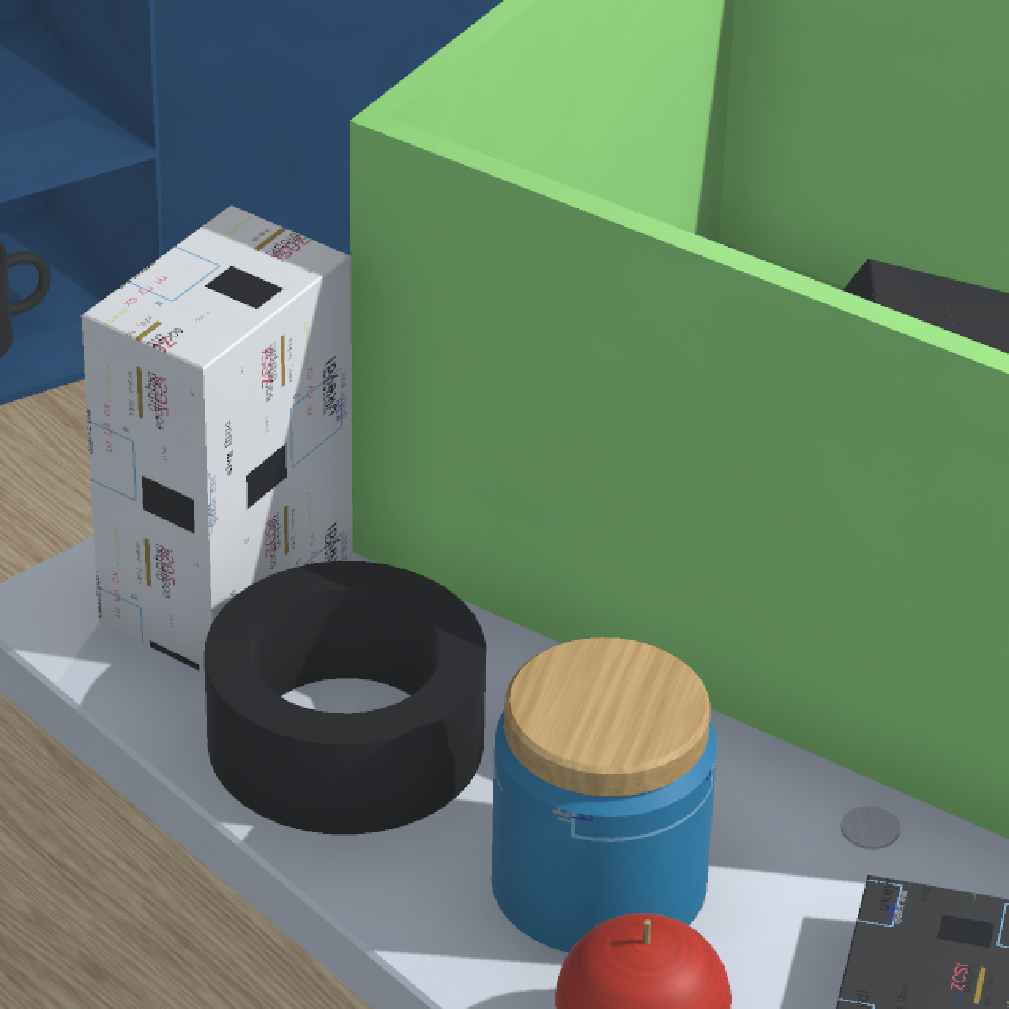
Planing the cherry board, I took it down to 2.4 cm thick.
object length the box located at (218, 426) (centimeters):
16
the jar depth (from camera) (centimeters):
148
